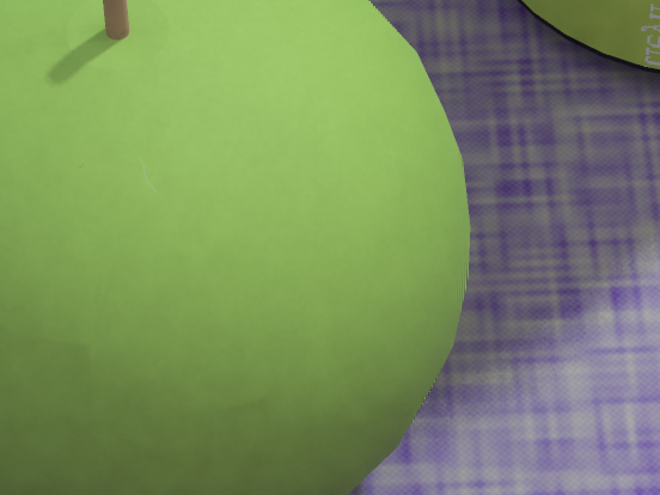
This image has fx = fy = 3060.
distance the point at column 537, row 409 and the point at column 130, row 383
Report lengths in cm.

Around 7.7cm

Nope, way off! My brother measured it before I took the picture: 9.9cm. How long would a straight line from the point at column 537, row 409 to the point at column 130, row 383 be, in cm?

9.9cm

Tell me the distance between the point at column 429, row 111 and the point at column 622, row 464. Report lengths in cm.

Around 7.5cm

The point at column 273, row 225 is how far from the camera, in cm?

Around 40.7cm

